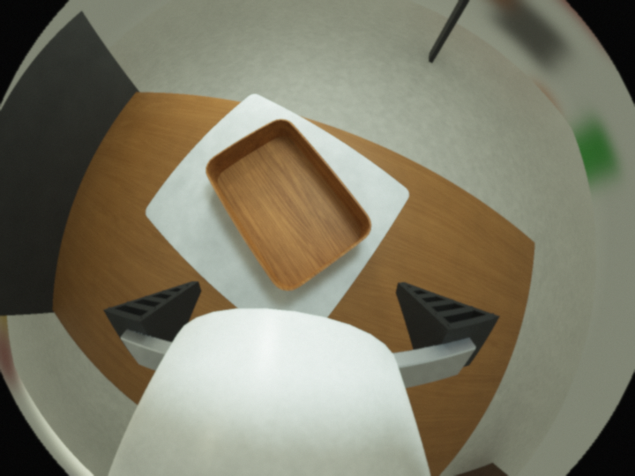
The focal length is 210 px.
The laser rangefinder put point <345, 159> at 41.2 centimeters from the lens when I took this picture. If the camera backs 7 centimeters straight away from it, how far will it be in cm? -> 48.2 centimeters.
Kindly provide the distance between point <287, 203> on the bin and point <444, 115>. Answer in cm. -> 151.9 centimeters.
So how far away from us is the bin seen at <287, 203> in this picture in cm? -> 38.6 centimeters.
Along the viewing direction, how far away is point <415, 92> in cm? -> 121.1 centimeters.
